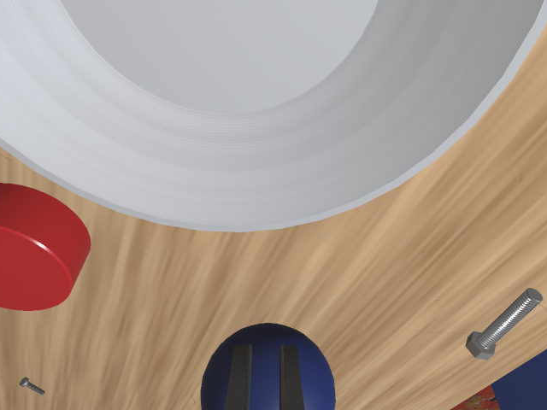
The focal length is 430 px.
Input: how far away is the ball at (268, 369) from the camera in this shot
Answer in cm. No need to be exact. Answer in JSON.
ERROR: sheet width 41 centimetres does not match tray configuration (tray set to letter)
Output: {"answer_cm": 19}
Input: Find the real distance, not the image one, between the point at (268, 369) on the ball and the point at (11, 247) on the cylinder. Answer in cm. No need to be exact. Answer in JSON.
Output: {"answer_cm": 12}
